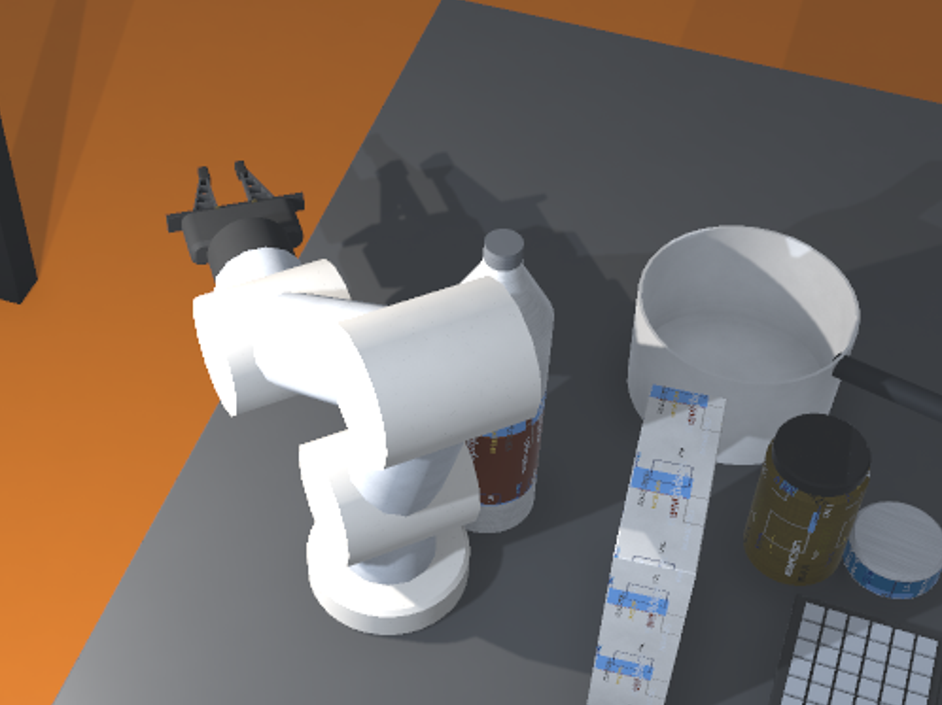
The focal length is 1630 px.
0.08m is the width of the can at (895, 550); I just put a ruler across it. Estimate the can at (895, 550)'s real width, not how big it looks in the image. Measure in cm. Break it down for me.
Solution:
Physical span ≈ 8.0 cm (given)
Answer: 8.0 cm
